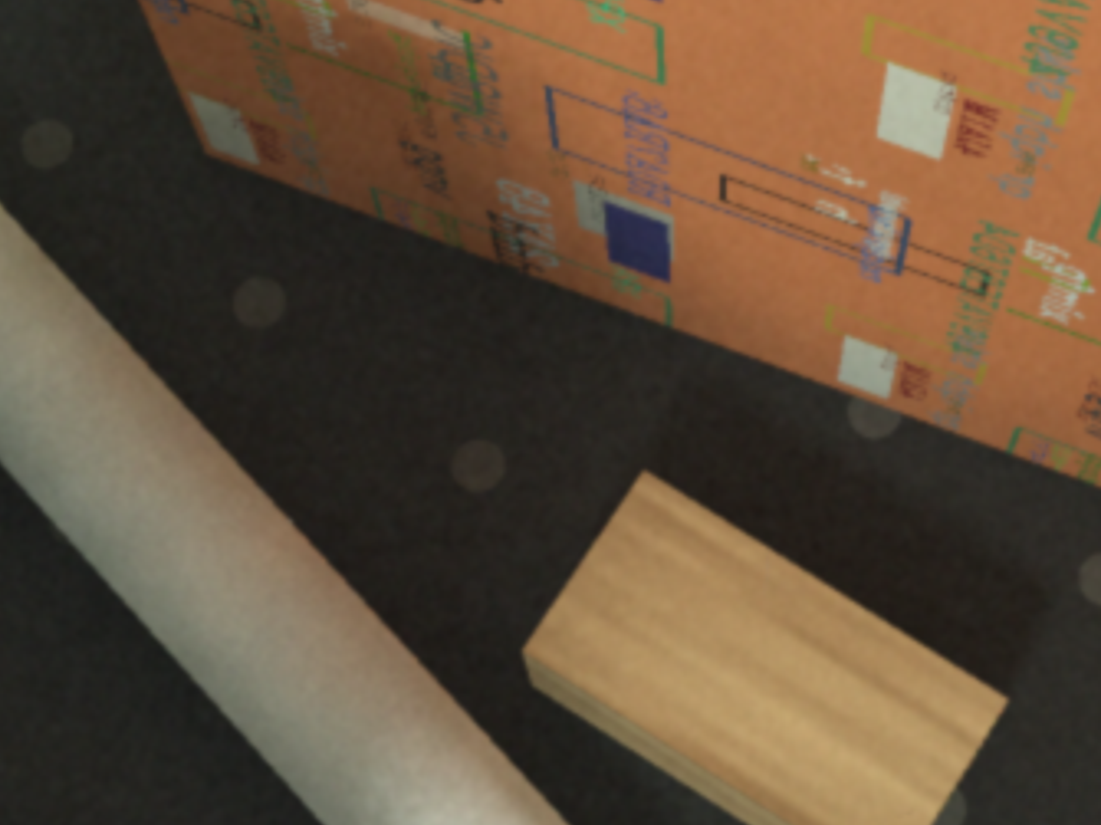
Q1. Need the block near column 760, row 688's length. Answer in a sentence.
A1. I make the block near column 760, row 688 about 60 millimetres.

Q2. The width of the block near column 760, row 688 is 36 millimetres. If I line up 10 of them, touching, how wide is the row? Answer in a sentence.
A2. That comes to 360 millimetres.

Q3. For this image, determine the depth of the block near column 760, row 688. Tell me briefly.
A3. 449 millimetres from the camera.

